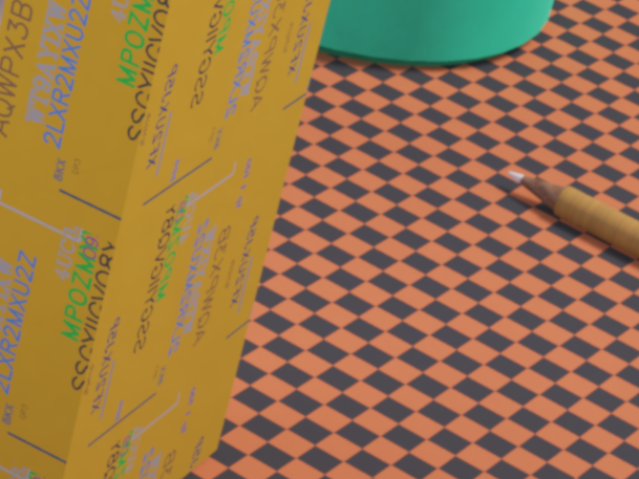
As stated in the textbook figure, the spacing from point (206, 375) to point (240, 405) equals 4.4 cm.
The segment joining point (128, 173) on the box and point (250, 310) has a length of 9.2 cm.
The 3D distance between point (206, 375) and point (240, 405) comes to 4.4 cm.
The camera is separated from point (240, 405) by 68.3 cm.
